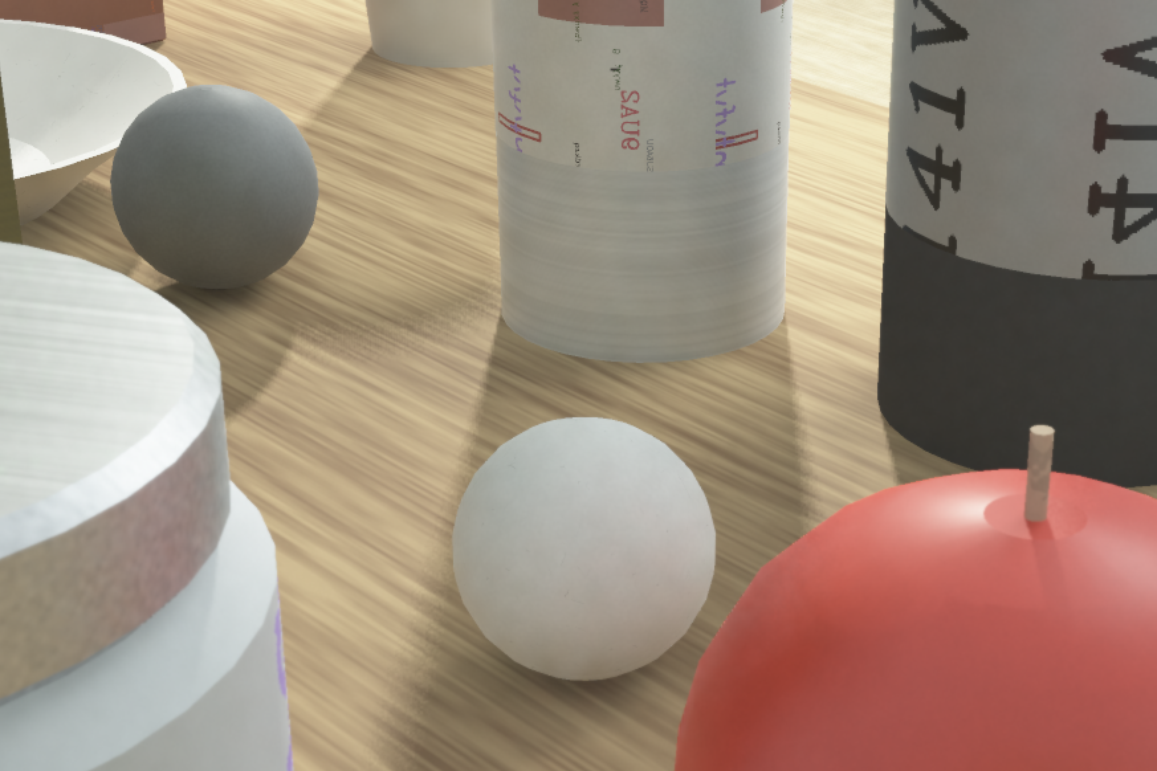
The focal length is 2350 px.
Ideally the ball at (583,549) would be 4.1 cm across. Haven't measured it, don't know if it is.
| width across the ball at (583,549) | 3.9 cm. |
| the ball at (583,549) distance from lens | 33.6 cm. |
